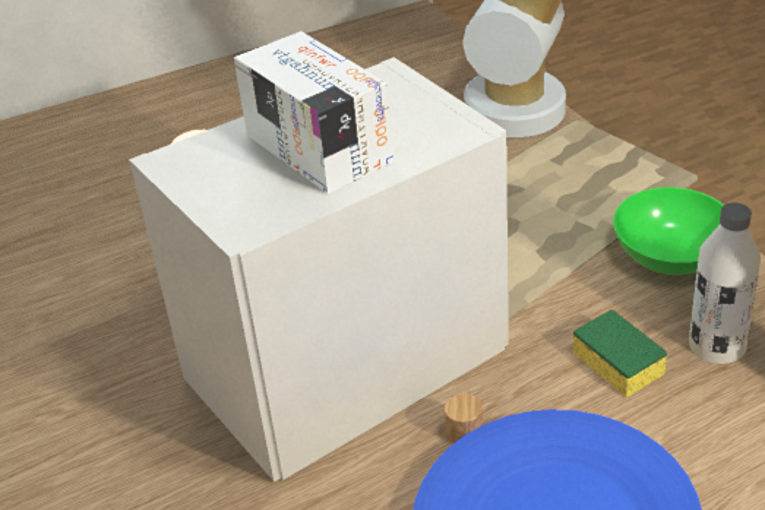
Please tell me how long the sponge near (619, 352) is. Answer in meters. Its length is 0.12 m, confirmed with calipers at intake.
0.12 m
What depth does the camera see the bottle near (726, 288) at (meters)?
Approx. 1.528 m
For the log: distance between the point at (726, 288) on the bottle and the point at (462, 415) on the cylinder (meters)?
Approx. 0.383 m
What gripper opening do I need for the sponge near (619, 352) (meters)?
Approx. 0.084 m
